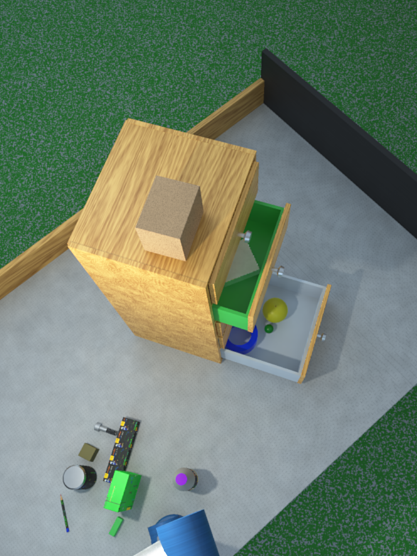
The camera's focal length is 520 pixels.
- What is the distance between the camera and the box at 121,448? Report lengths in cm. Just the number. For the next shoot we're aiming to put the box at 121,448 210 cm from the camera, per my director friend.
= 153.8
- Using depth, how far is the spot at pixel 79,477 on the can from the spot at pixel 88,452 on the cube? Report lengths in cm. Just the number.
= 10.7
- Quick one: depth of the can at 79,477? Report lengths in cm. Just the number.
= 143.5
